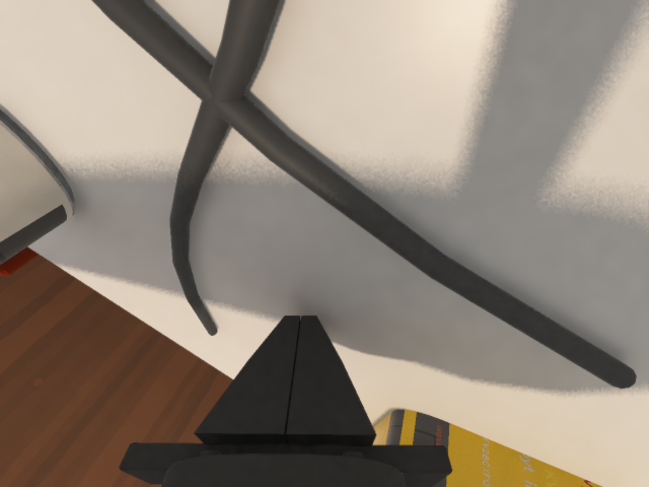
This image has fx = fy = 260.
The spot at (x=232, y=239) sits 0.095 m from the camera.
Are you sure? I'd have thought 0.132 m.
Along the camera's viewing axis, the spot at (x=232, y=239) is 0.095 m out.
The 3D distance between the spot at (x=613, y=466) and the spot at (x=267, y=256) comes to 0.172 m.
